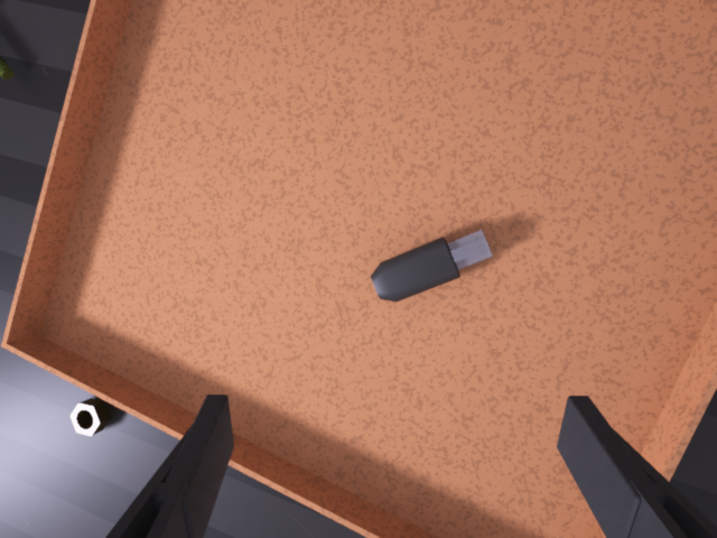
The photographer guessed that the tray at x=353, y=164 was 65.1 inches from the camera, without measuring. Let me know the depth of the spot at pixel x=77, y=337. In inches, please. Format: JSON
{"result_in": 9.5}

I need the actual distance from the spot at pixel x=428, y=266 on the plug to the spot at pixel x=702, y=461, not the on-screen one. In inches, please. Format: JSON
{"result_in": 5.3}

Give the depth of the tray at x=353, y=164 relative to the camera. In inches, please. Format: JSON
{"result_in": 8}

